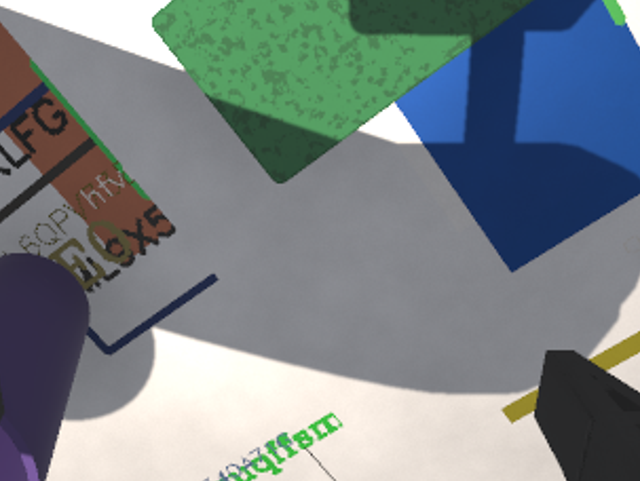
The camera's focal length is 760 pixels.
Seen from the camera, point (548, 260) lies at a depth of 302 mm.
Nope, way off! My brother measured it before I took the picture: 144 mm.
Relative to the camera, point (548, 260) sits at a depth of 144 mm.
